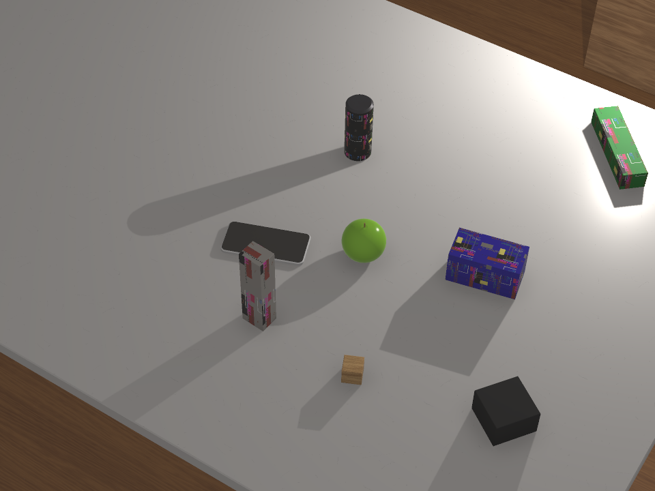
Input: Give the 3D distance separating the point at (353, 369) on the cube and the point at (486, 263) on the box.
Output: 1 foot
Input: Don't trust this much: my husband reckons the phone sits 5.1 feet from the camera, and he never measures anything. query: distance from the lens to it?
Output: 7.8 feet
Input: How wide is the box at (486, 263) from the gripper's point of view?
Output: 0.4 feet
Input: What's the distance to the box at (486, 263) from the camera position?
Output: 7.5 feet
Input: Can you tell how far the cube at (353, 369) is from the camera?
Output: 7.1 feet
